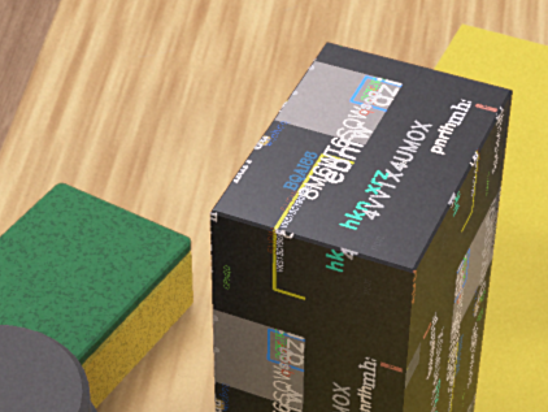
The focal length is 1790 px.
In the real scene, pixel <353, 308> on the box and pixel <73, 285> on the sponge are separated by 7.7 in, point to point.
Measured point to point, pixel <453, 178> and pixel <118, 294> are 7.6 in apart.
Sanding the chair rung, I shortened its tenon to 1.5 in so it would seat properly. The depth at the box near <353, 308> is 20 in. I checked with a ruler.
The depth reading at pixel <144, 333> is 27.1 in.
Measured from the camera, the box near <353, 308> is 20 in away.
